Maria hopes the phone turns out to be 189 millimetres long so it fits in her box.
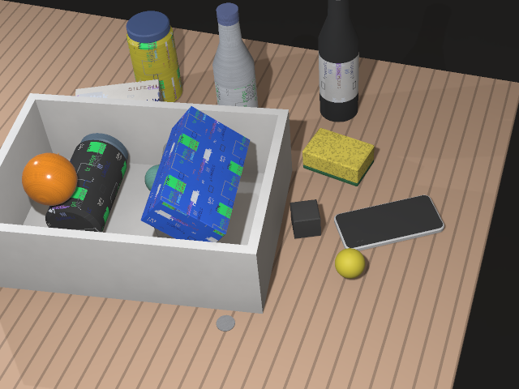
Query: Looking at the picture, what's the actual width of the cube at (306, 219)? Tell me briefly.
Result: Width-wise, the cube at (306, 219) comes in at 38 millimetres.
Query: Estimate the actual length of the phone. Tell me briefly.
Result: The true length of the phone, not its pixel size, is 141 millimetres.
